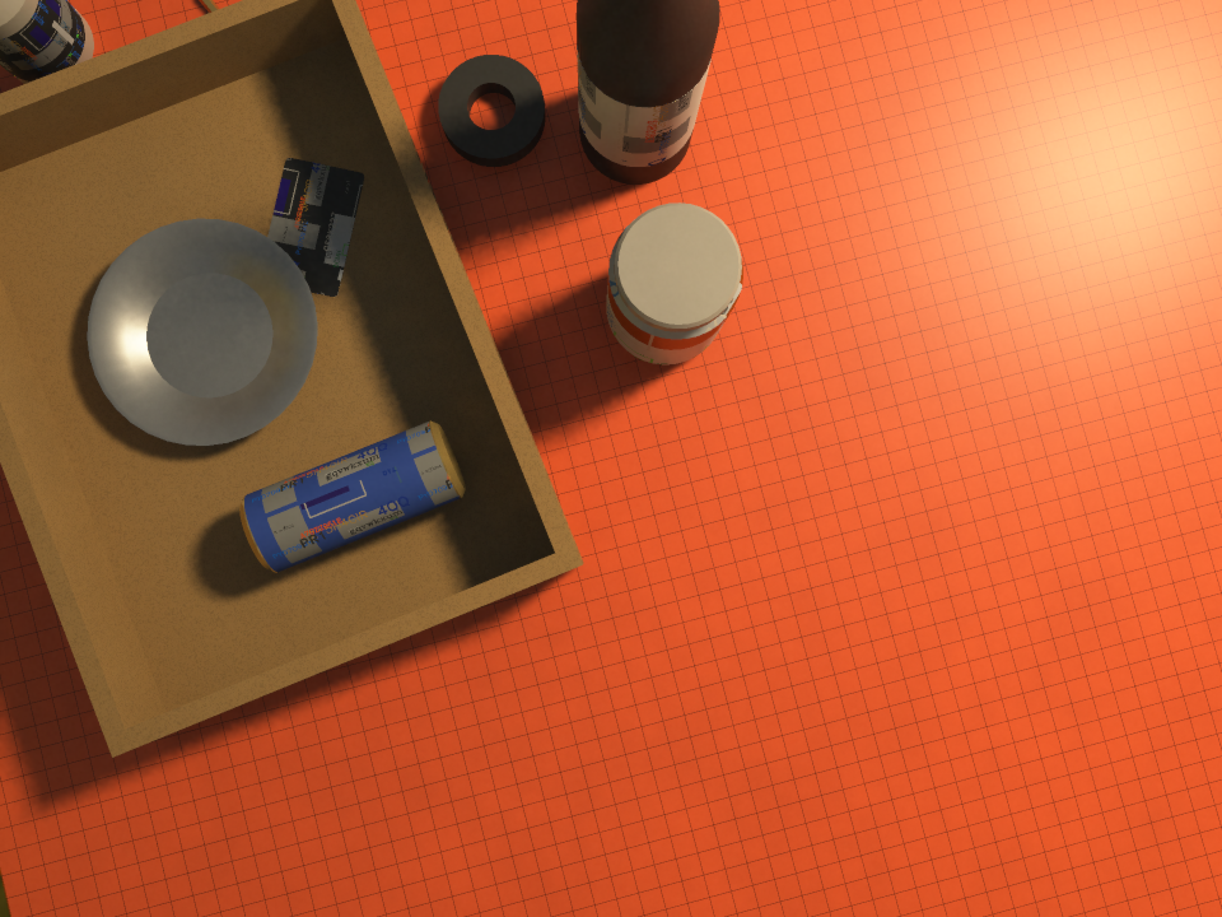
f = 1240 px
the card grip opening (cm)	5
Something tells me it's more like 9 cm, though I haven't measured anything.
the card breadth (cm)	5
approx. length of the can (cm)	14
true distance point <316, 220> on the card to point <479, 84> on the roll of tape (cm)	14
